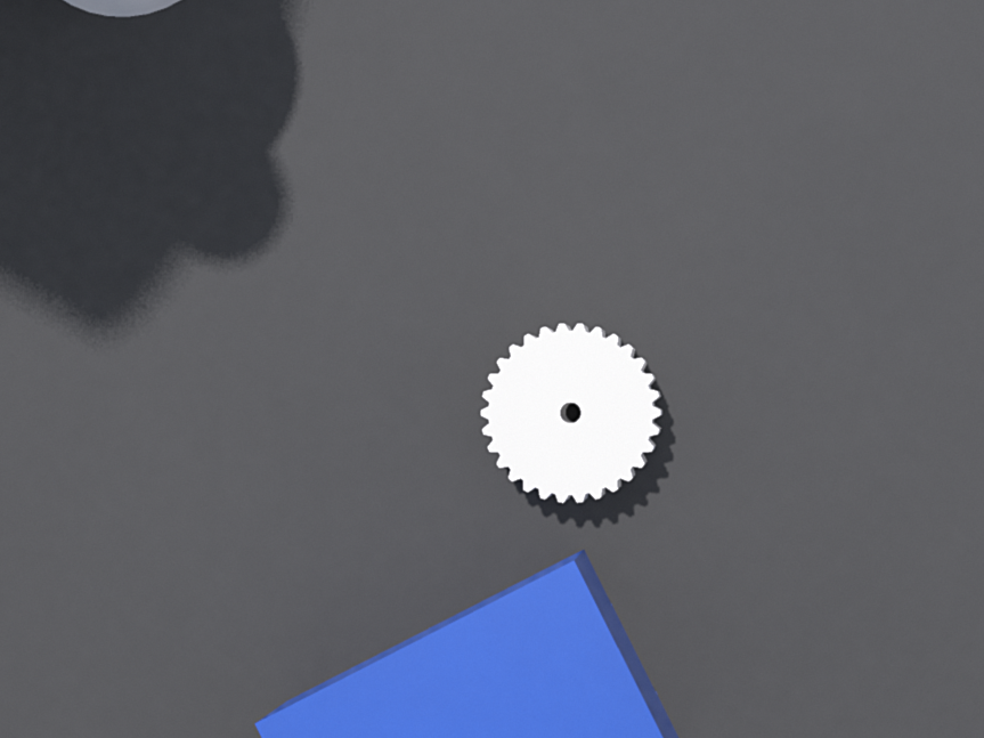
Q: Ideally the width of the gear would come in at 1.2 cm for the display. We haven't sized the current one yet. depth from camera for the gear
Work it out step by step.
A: True size ≈ 4.7 cm
Opposite edges: (481, 412), (661, 412)
Size in pixels = 661 - 481 = 180 px
Focal length ≈ 2090 px
Depth = focal length × true size / size in pixels = 2090 × 4.7 / 180 = 54.6 cm
